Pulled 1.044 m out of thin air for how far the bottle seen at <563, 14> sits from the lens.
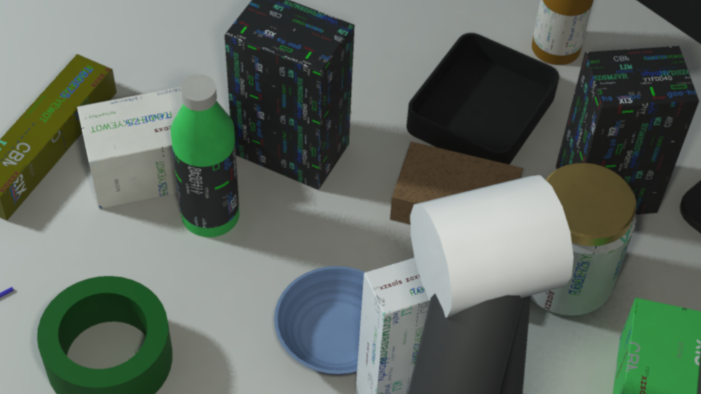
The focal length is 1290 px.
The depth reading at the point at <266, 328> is 1.158 m.
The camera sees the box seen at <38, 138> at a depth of 1.236 m.
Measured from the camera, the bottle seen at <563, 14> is 1.307 m away.
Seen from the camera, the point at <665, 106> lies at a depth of 1.121 m.
